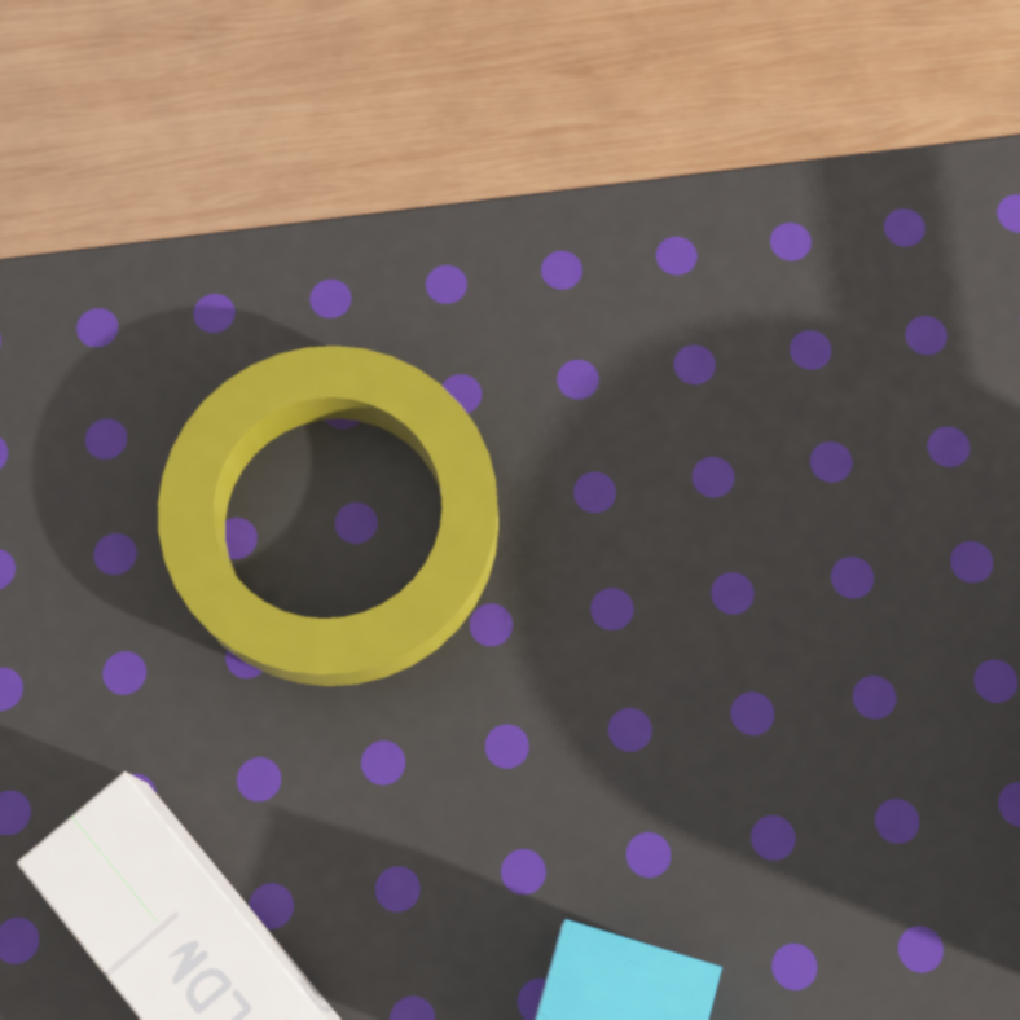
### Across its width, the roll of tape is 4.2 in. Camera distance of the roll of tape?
22.1 in from the camera.

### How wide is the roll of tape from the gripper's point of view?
According to the information above, 4.2 in.

